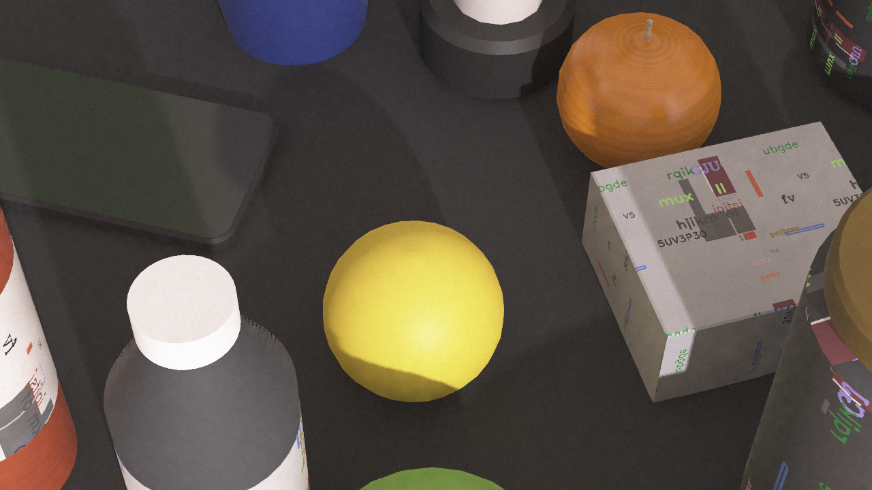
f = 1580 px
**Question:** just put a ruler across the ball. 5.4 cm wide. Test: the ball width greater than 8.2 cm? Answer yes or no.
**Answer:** No.

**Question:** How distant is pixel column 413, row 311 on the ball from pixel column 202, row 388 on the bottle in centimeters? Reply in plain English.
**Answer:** I get 10.1 cm.

